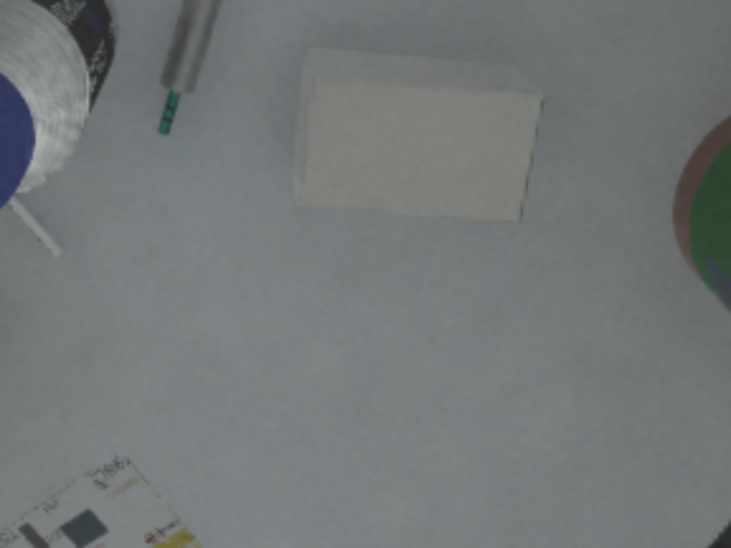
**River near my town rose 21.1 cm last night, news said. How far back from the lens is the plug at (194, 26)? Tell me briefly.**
Somewhere near 36.1 cm.

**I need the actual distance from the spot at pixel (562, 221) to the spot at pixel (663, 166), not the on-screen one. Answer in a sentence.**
I get 3.3 cm.

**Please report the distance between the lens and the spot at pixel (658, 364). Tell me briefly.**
42.2 cm, roughly.

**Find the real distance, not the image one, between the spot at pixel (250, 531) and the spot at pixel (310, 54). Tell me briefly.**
approx 16.2 cm

